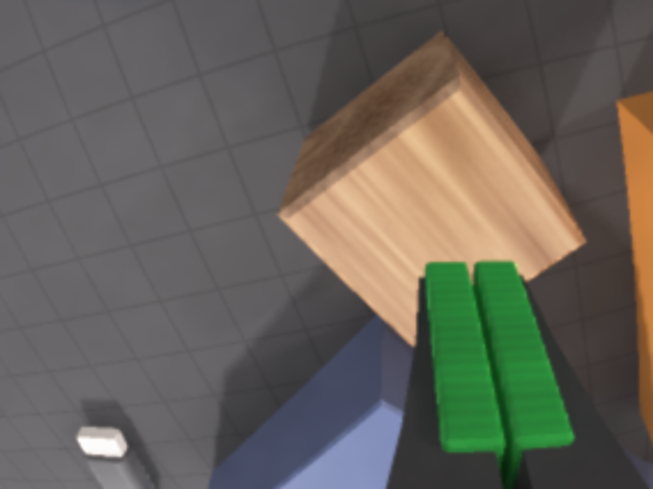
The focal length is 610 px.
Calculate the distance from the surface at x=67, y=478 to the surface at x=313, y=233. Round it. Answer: Approximately 0.17 m
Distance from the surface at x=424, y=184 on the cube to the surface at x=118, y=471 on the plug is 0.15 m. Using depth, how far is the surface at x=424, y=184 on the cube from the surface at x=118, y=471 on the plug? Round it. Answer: 0.15 m
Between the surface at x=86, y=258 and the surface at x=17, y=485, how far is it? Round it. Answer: Approximately 0.13 m
